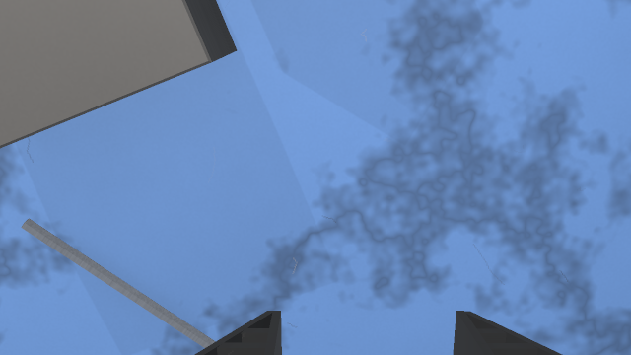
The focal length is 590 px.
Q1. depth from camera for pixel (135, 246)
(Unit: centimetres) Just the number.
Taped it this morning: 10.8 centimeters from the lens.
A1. 10.8

